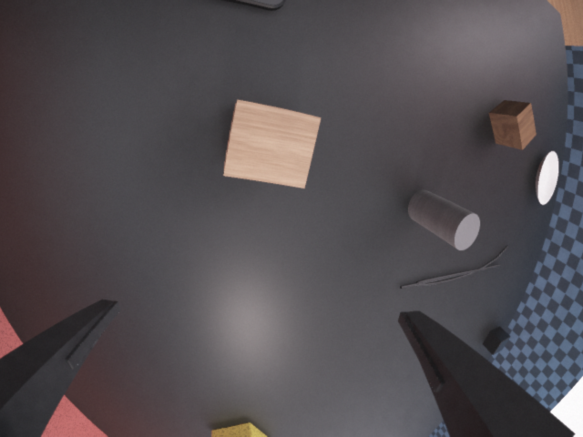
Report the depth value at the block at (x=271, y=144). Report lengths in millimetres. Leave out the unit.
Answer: 139
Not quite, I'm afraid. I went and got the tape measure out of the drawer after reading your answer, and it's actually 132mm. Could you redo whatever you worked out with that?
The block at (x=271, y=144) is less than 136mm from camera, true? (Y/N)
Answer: Y
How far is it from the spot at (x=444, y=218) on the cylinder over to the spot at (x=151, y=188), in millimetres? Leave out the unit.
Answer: 215
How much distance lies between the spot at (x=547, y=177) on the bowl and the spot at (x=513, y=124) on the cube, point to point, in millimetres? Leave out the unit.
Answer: 194
